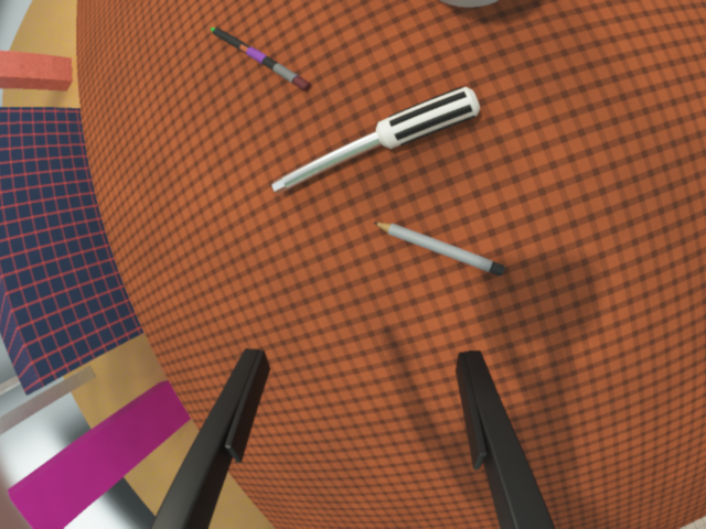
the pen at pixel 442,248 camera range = 20.5 cm
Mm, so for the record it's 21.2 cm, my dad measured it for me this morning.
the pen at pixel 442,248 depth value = 21.2 cm
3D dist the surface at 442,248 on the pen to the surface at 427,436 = 16.5 cm
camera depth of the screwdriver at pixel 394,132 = 19.4 cm
